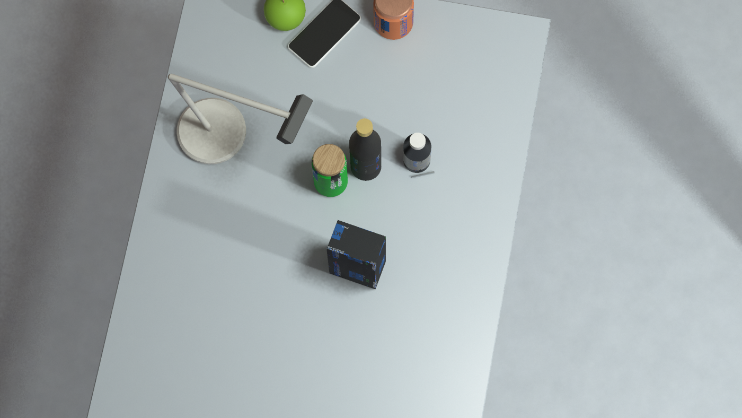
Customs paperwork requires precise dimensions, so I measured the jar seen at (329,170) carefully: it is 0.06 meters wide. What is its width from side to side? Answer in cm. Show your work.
Actual span = 6.0 cm (from the question)
No estimate is needed, so the answer is 6.0 cm.
